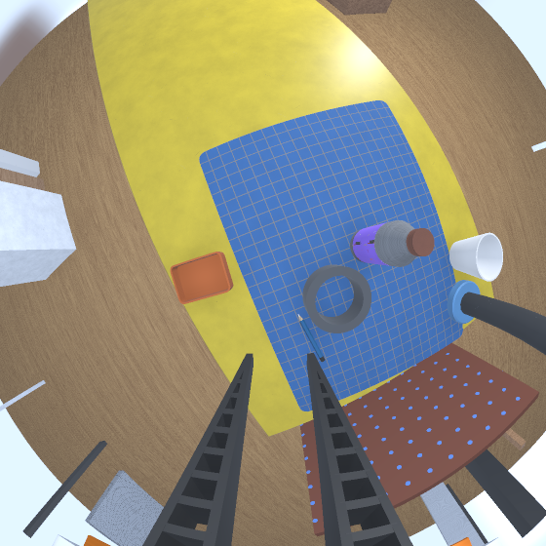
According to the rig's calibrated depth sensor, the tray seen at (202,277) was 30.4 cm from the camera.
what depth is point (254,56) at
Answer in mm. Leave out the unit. 276
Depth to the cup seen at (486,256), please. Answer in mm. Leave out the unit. 260
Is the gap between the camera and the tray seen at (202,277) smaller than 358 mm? yes
